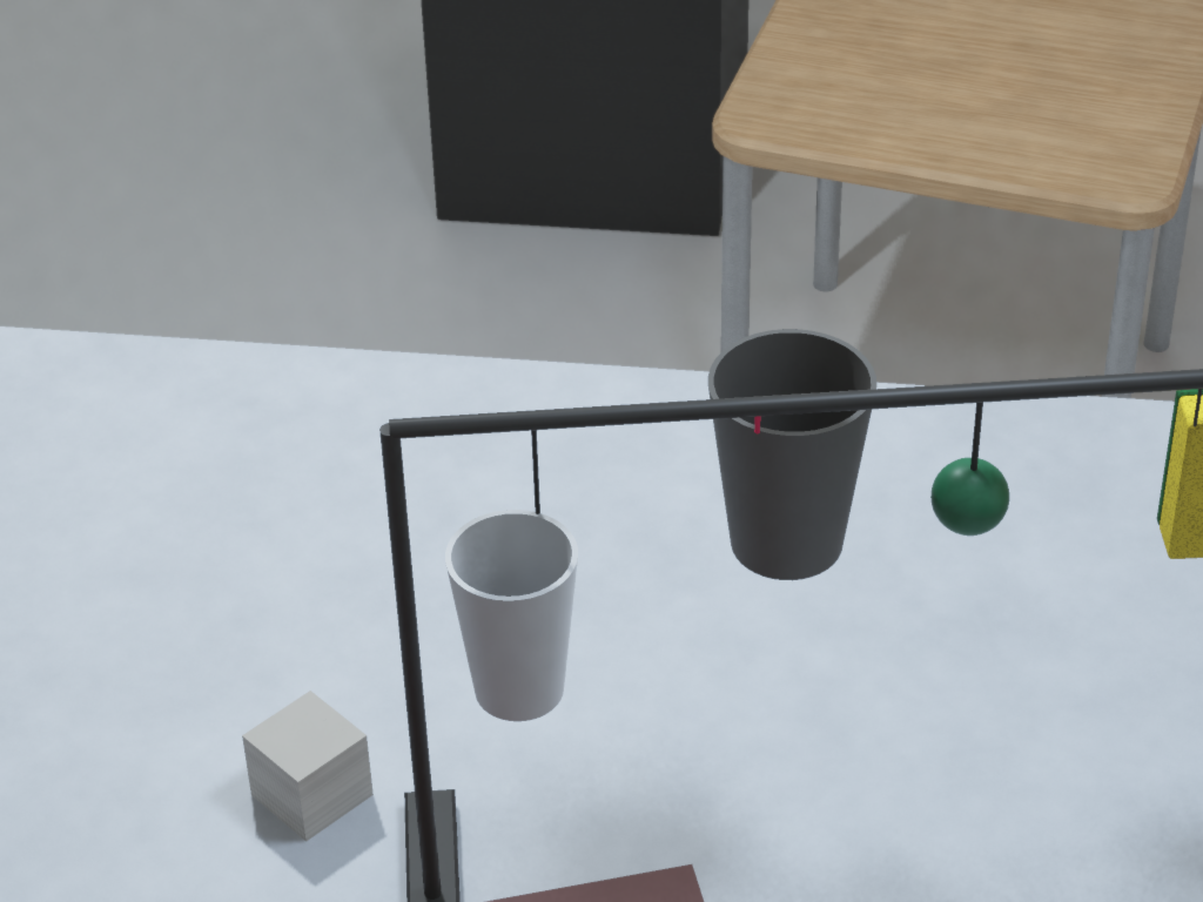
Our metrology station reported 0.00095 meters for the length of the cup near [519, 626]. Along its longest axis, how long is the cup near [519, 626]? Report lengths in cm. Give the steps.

0.00095 meters can't be right, so I'll go by the picture.
Depth ≈ 137.3 cm
Opposite edges: (511, 510), (511, 720)
Size in the image = 720 − 510 = 210 px
Focal length ≈ 2720 px
Real size = depth × size in the image ÷ focal length = 137.3 × 210 ÷ 2720 = 10.6 cm
